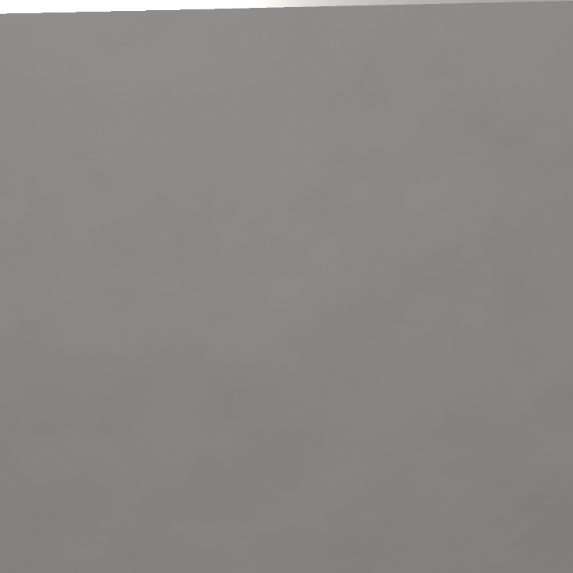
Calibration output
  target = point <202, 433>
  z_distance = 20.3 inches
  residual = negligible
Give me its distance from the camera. 20.3 inches.
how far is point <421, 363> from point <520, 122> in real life It comes to 5.2 inches.
